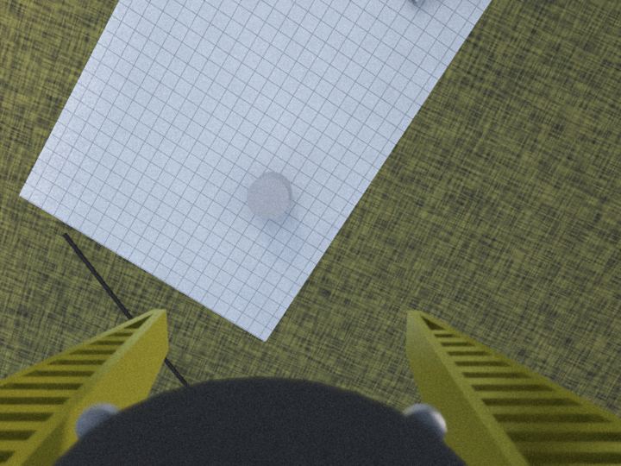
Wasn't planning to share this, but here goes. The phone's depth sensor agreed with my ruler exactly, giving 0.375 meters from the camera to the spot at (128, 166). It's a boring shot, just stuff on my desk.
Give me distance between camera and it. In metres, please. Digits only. 0.375
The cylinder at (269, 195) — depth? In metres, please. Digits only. 0.345
